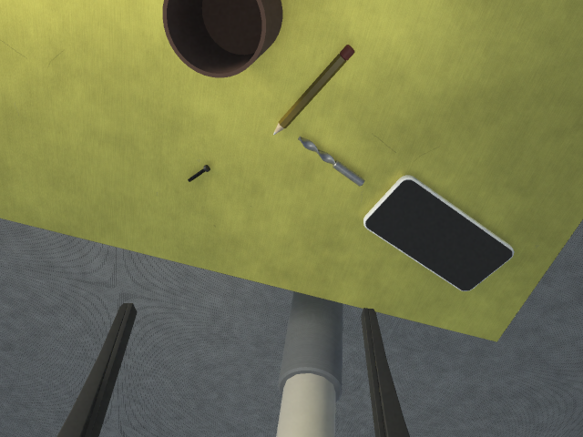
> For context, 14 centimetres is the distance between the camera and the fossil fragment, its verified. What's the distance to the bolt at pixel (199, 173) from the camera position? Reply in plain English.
Maybe 44.3 centimetres.
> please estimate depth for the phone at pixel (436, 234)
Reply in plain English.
44.5 centimetres or so.
